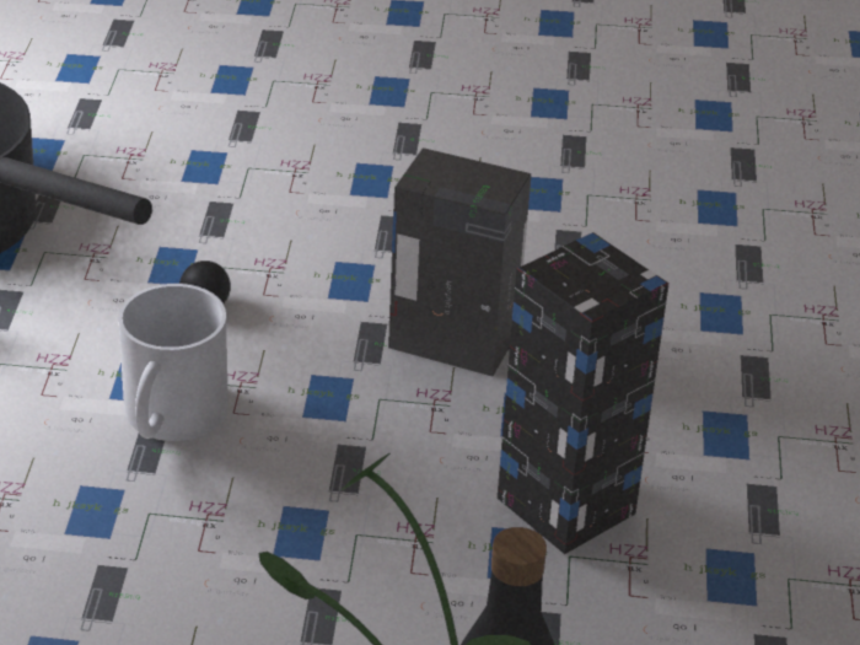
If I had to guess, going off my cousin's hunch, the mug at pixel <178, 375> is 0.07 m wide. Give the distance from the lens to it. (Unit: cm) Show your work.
Real size ≈ 7.9 cm
Edges: (122, 365), (226, 359)
Apparent size = √((226 − 122)² + (365 − 359)²) = 104 px
Focal length ≈ 2030 px
Depth = focal length × real size ÷ apparent size = 2030 × 7.9 ÷ 104 = 154.2 cm
